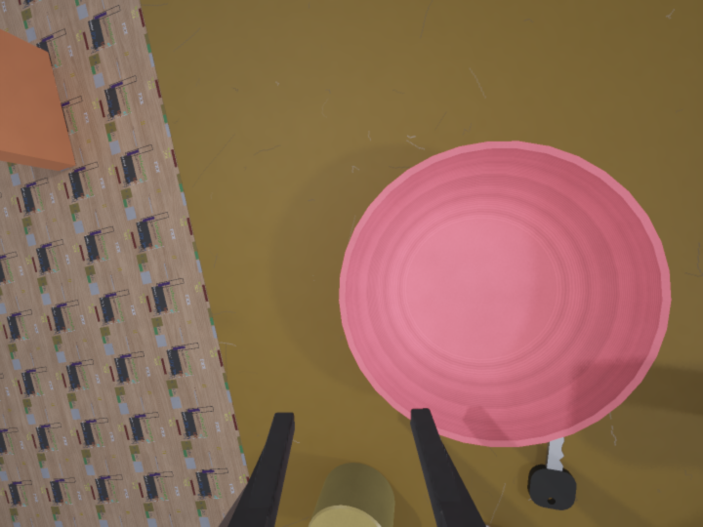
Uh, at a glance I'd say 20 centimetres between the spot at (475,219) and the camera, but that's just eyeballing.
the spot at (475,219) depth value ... 17 centimetres
